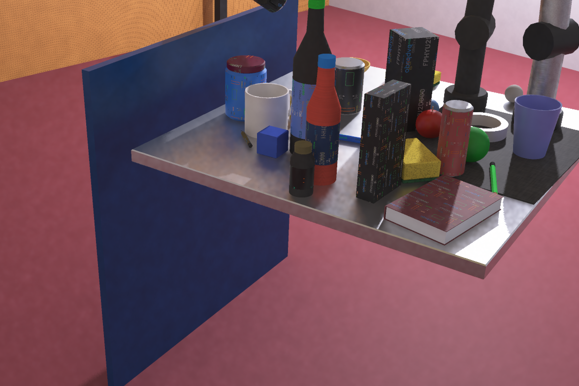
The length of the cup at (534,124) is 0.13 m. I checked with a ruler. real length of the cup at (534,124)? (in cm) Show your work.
Physical span = 13.0 cm (as stated)
Answer: 13.0 cm
